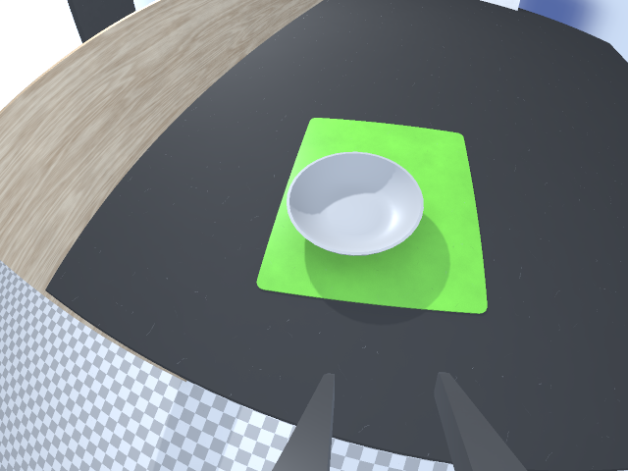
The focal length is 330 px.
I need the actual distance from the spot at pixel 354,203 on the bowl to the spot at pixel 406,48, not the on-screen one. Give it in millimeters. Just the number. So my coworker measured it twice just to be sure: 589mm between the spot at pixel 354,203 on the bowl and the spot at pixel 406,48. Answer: 589
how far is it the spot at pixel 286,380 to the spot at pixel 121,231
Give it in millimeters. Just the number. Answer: 340
